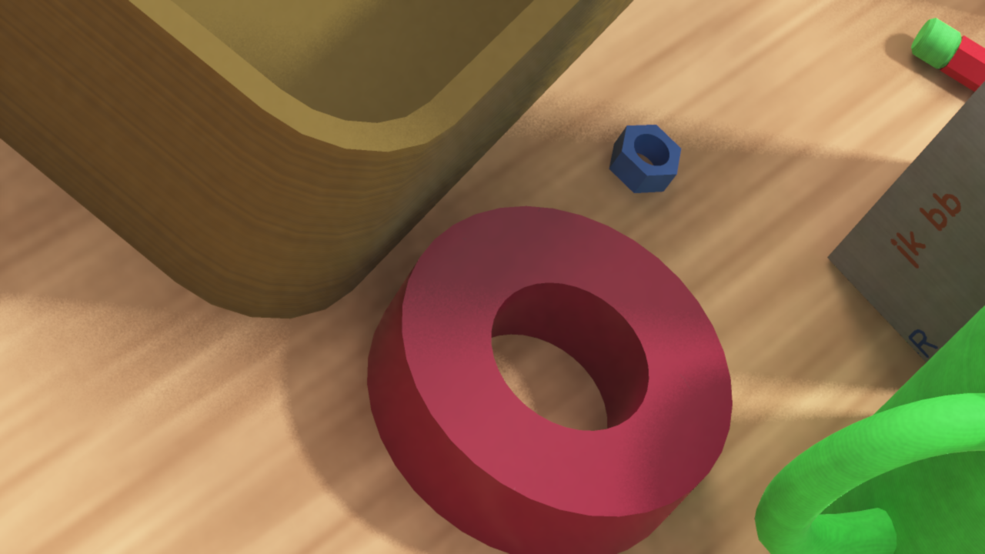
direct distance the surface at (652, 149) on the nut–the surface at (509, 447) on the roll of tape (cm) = 10.1
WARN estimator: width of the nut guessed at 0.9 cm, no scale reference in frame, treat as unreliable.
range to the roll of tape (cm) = 40.6
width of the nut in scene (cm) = 1.4
